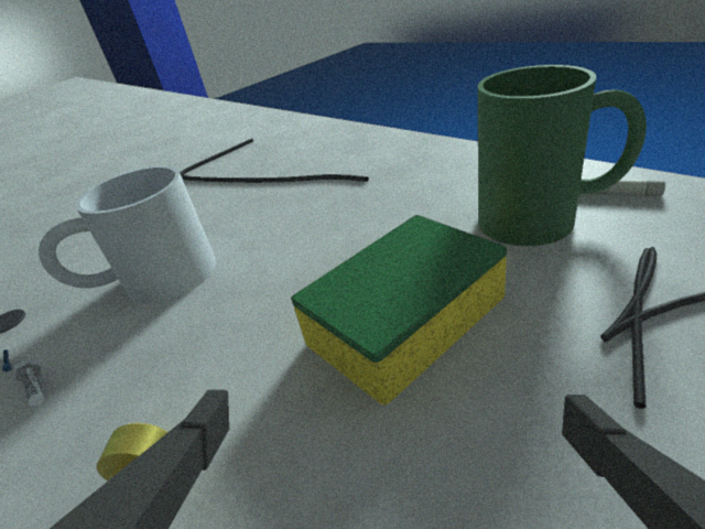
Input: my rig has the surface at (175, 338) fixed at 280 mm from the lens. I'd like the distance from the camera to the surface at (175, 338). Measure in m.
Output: 0.28 m.
